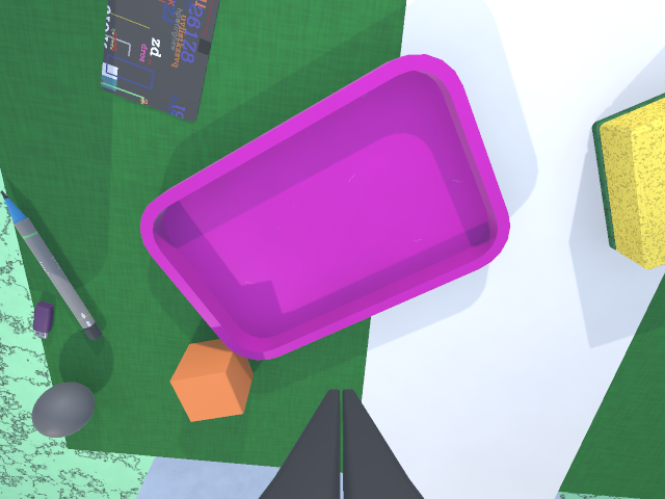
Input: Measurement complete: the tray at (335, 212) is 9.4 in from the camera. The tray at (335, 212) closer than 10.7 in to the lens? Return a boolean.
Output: True
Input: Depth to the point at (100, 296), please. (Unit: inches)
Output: 10.6
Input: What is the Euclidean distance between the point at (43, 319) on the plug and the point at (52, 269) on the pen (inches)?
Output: 1.8
